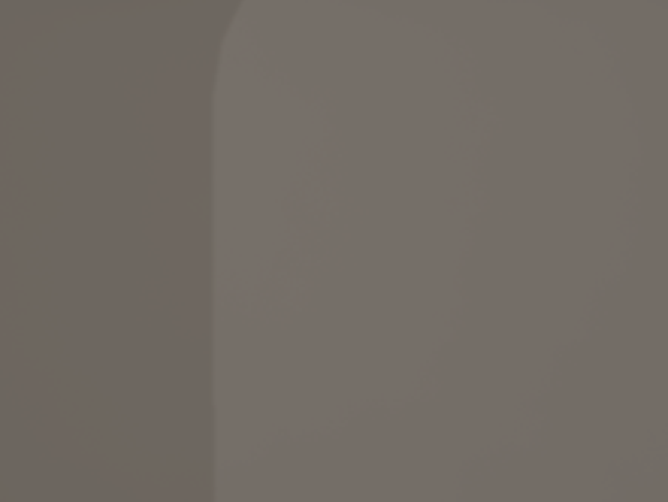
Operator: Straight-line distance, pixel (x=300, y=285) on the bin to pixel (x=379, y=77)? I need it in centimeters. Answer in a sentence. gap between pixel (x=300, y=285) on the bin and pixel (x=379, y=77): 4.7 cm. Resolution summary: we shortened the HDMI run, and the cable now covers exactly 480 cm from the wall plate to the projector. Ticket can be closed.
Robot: I get 4.7 cm.
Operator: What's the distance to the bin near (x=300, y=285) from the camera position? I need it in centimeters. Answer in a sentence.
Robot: The depth is 23.3 cm.
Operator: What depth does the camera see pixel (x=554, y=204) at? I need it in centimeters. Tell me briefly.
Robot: Depth: 23.3 cm.
